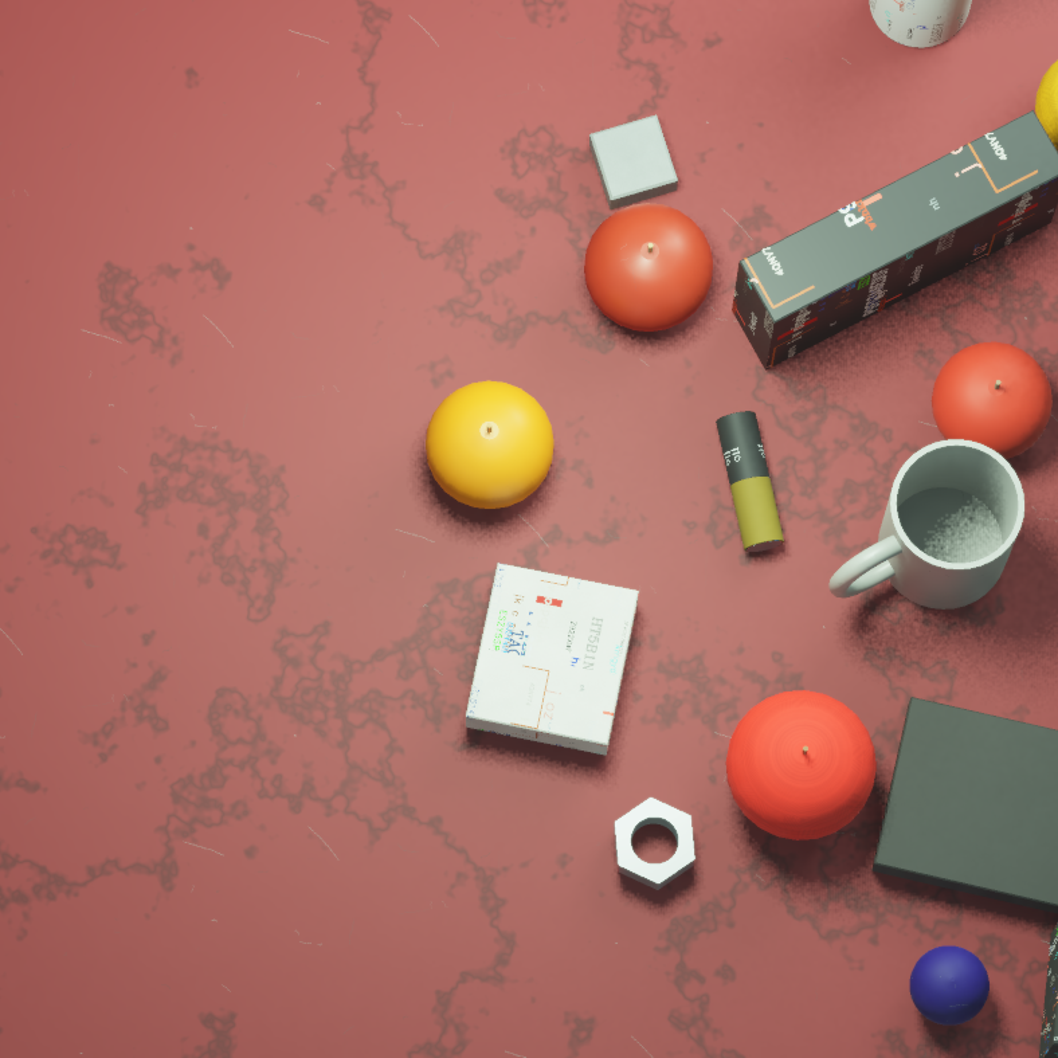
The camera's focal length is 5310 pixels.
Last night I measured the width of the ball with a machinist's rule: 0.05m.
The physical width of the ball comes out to 0.05m.
